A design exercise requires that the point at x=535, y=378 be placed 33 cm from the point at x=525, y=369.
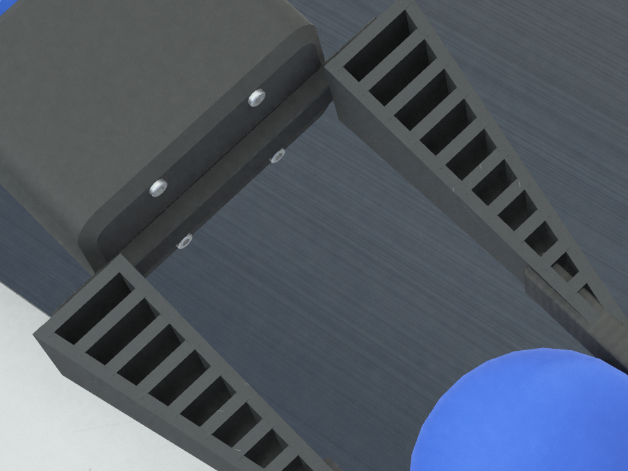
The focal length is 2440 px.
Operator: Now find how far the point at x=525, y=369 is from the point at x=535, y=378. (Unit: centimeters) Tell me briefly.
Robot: Looks like 0.5 cm.
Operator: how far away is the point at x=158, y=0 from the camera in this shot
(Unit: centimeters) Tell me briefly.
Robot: Around 62.3 cm.
